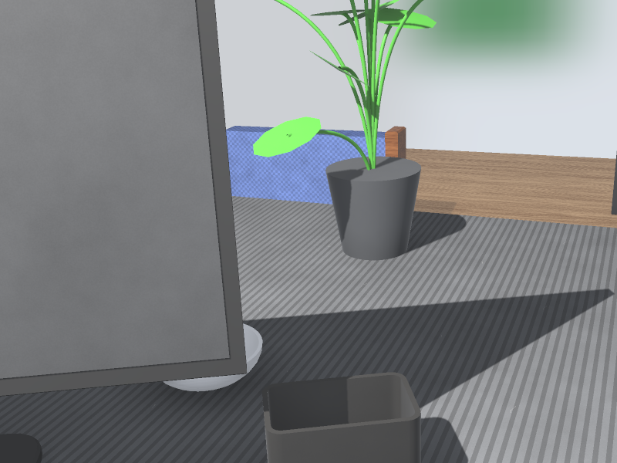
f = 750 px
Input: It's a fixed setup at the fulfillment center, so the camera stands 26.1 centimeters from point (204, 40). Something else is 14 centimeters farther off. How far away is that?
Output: 40.1 centimeters
